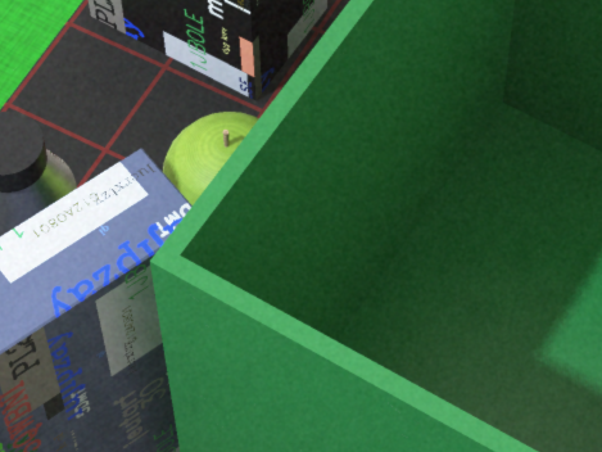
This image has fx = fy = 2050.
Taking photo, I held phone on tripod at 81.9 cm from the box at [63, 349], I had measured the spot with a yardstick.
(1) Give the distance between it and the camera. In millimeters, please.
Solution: 819 mm
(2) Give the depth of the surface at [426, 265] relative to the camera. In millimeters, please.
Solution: approx. 1030 mm
